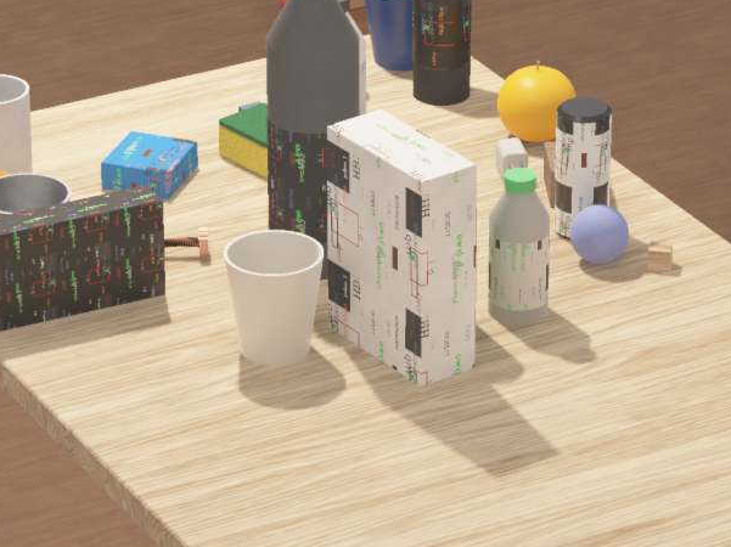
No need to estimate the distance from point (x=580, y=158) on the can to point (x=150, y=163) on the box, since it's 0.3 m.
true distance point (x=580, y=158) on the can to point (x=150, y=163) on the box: 0.3 m
